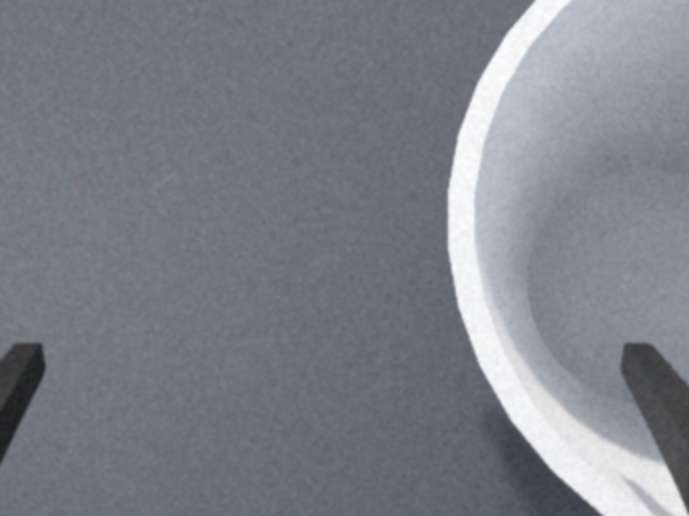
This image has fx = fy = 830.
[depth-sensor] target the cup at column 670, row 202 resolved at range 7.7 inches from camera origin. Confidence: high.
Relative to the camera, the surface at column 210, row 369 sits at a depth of 8.3 inches.
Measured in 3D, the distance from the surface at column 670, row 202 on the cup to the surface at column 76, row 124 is 6.1 inches.
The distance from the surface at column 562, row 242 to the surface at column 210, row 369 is 3.6 inches.
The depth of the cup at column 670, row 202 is 7.7 inches.
